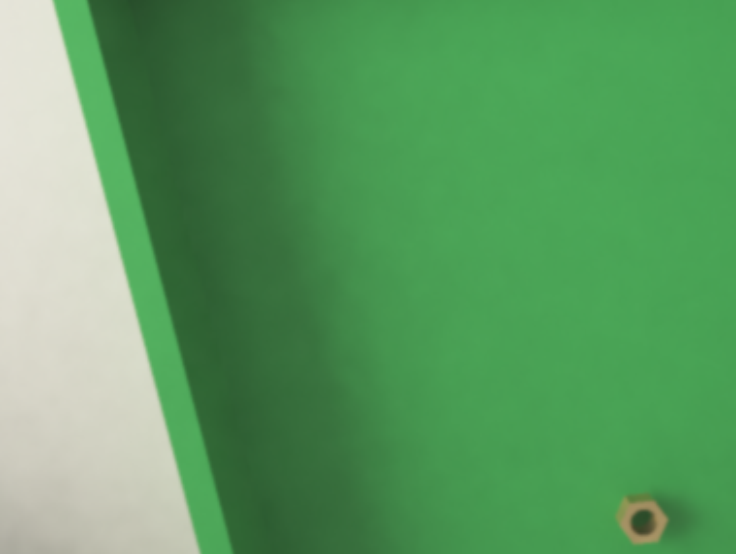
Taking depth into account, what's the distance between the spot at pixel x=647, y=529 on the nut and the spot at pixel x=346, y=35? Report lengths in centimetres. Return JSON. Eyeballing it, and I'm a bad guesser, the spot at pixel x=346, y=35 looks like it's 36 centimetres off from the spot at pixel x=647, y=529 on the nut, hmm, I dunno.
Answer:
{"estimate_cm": 13.4}
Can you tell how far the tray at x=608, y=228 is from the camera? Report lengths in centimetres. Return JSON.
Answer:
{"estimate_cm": 18}
